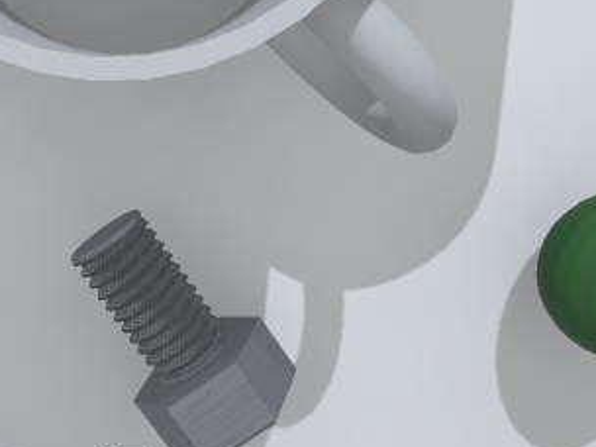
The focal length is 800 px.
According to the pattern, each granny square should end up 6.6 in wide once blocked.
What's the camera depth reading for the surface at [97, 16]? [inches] about 7 in
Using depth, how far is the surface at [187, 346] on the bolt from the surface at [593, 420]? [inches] about 4.6 in
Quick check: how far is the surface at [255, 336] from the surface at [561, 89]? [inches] about 3.8 in
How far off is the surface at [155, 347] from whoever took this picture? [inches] about 6.9 in
